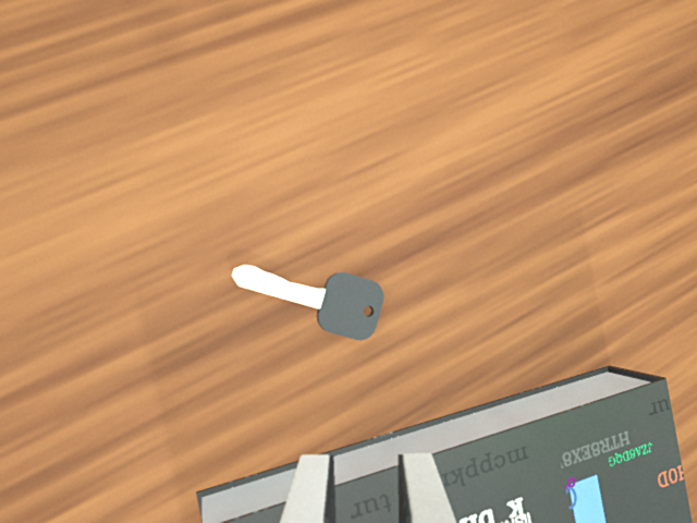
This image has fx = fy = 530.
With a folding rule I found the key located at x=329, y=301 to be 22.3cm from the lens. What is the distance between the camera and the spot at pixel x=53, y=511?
19.6cm
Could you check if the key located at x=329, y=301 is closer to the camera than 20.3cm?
No
